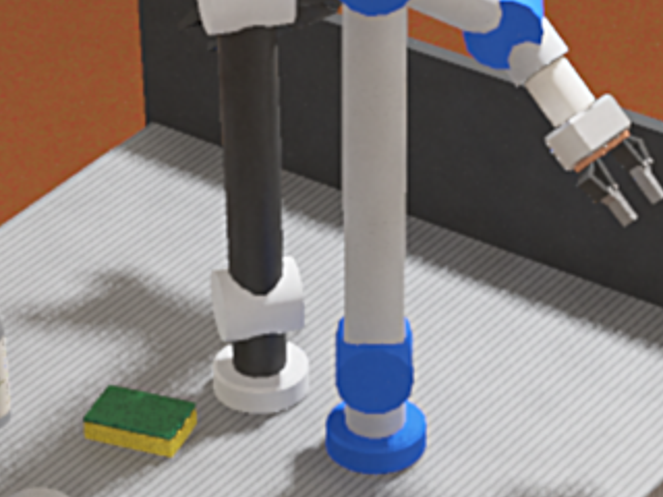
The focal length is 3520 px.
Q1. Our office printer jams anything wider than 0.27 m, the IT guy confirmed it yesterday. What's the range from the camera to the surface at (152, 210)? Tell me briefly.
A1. About 4.21 m.

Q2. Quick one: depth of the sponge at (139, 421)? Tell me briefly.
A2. Roughly 3.79 m.

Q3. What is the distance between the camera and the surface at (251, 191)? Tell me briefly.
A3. Estimated at 3.71 m.

